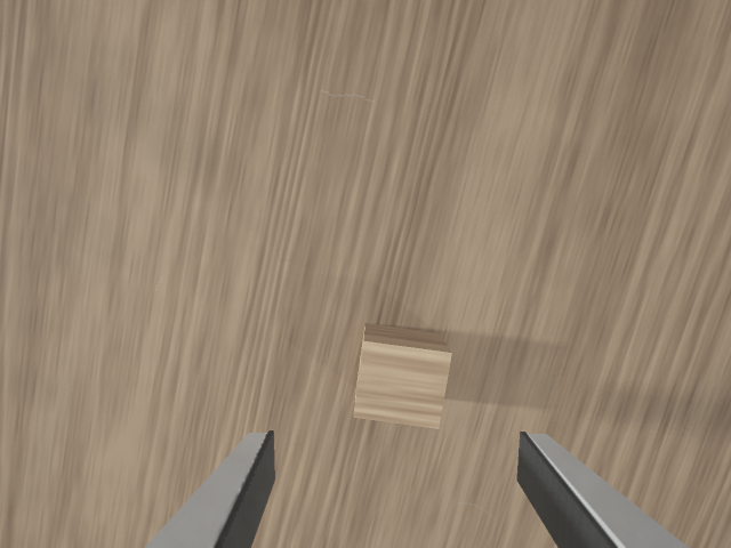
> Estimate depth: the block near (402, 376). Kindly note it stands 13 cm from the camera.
Based on your figure, 13 cm.
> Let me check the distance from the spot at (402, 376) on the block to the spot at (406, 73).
12 cm
